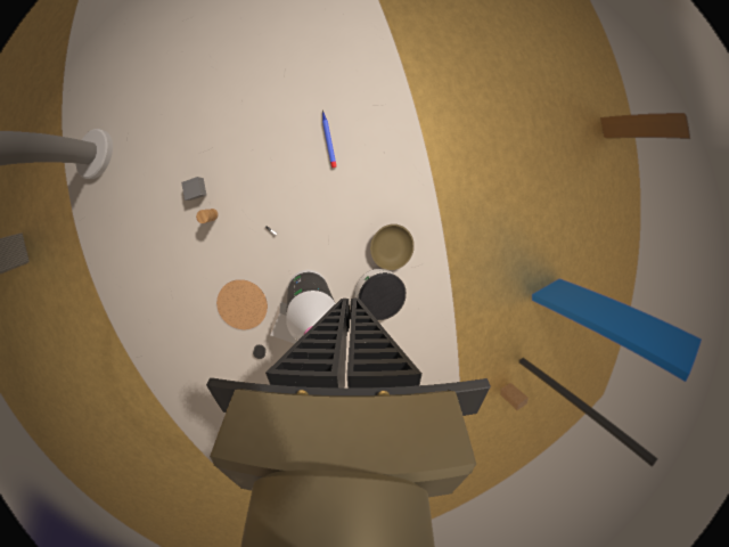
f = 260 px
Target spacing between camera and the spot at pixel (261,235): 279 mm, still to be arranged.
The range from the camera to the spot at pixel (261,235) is 391 mm.
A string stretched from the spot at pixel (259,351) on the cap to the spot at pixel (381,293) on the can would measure 235 mm.
